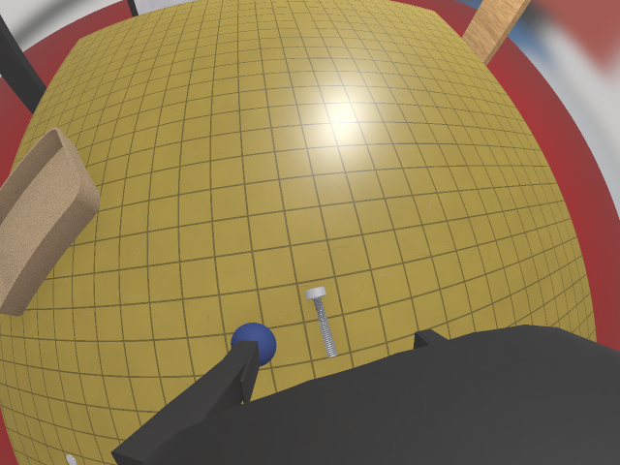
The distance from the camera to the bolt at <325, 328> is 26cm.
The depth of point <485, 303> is 30.1cm.
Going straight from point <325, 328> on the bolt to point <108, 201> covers 33cm.
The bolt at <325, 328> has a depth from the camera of 26cm.
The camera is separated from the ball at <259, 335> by 22.6cm.
